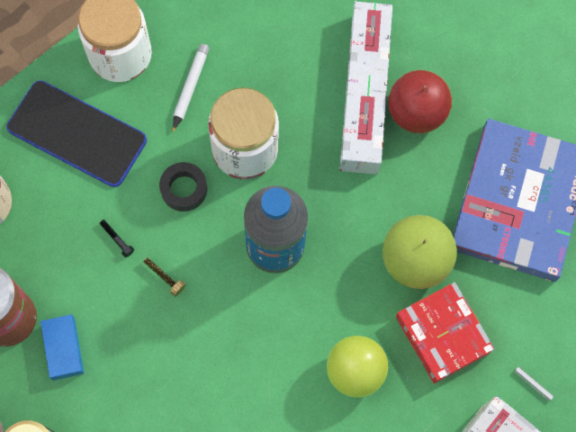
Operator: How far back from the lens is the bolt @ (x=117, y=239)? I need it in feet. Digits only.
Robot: 4.2
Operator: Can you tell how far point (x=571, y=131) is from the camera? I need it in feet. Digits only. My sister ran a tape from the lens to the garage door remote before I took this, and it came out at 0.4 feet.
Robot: 4.3
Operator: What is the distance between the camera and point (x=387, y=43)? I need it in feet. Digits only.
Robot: 4.3
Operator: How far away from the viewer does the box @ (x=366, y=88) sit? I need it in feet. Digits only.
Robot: 4.2
